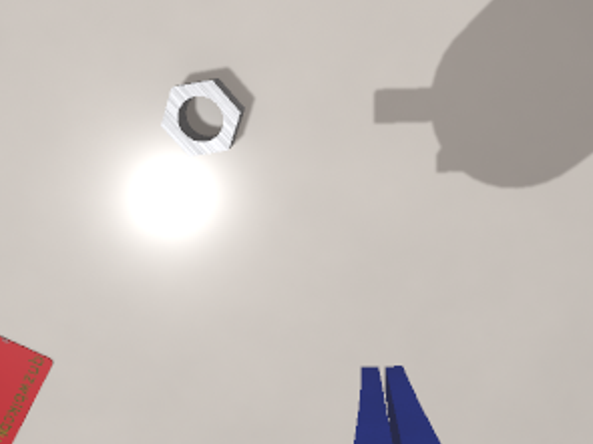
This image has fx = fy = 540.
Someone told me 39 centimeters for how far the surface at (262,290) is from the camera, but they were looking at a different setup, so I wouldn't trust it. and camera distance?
29.6 centimeters
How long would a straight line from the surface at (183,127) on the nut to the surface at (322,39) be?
7.7 centimeters
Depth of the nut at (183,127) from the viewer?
26 centimeters
